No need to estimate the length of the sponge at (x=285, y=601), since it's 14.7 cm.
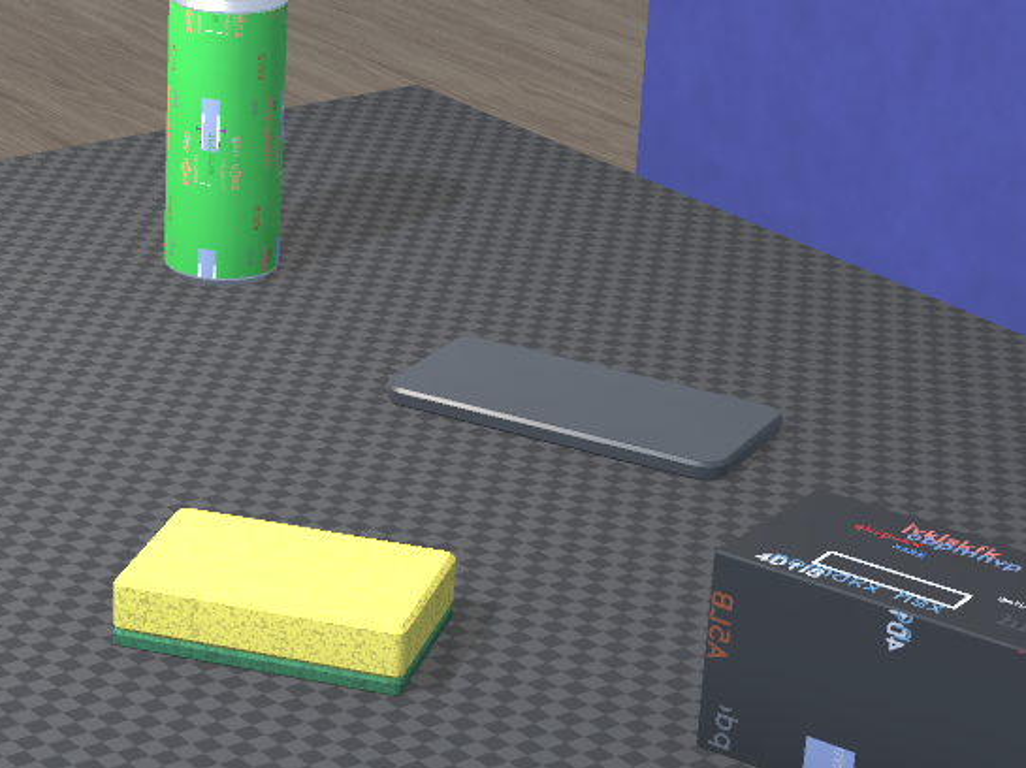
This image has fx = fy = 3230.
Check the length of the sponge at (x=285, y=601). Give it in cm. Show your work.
True size = 14.7 cm (your figure)
No estimate is needed, so the answer is 14.7 cm.
